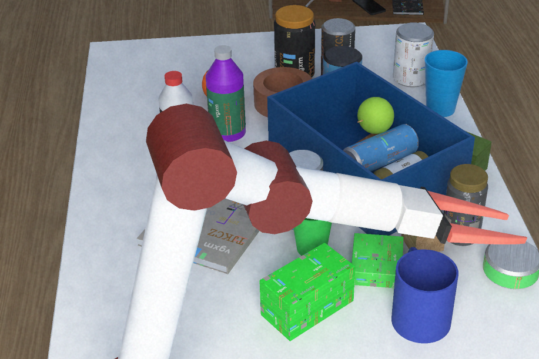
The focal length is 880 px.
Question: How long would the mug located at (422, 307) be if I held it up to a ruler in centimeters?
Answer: About 12.9 cm.

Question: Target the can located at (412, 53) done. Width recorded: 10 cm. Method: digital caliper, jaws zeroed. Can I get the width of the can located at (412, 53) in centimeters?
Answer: 10 cm.

